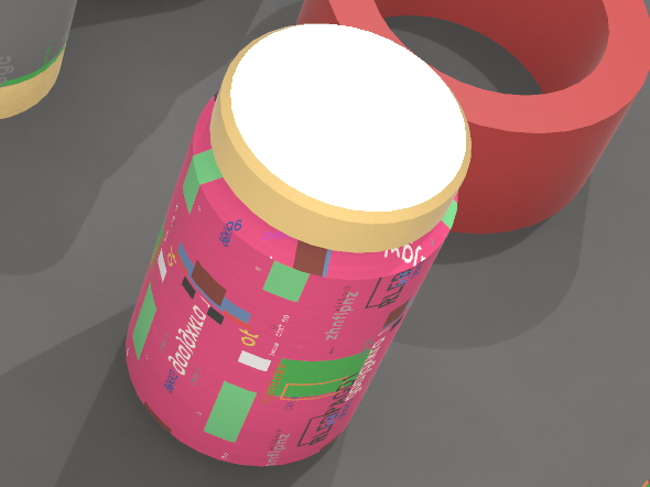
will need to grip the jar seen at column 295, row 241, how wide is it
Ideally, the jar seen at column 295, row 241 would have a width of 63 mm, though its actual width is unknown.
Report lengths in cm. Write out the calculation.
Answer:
Depth ≈ 47.2 cm
Opposite edges: (175, 186), (410, 304)
Size in the image = √((410 − 175)² + (304 − 186)²) = 263 px
Focal length ≈ 1940 px
Actual size = depth × size in the image / focal length = 47.2 × 263 / 1940 = 6.4 cm
